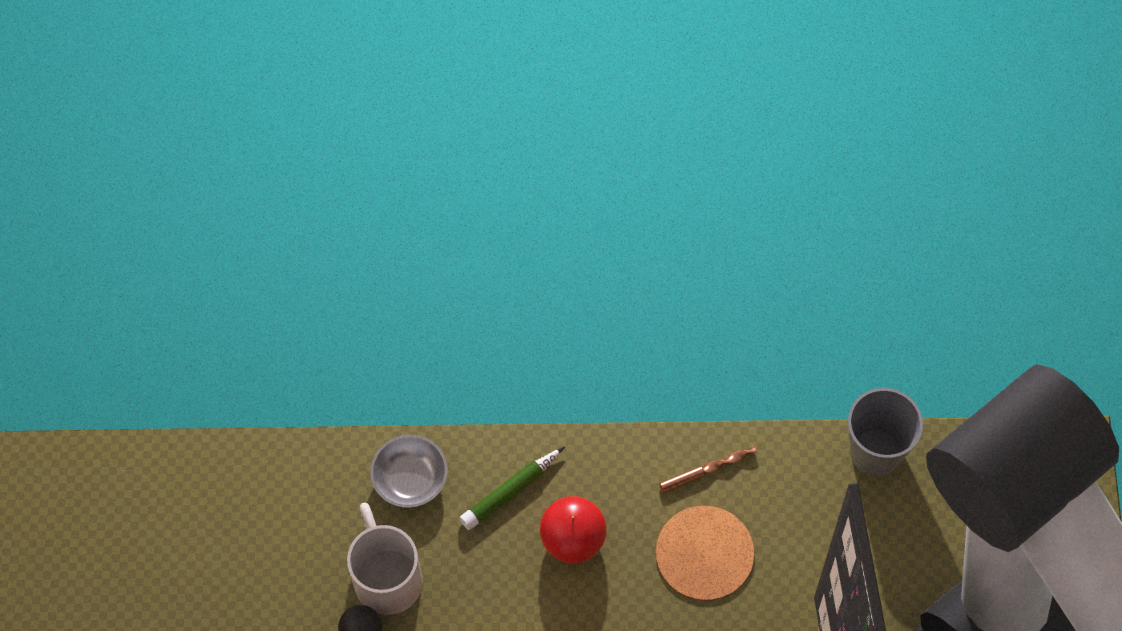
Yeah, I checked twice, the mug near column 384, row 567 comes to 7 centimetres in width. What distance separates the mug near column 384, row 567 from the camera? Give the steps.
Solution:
Actual size: about 7.0 cm (as stated)
Edge pixels: (348, 565), (416, 550)
Size in the image = sqrt((416 - 348)^2 + (565 - 550)^2) = 70 px
Focal length: about 2370 px
Depth = focal length * actual size / size in the image = 2370 * 7.0 / 70 = 237.0 cm
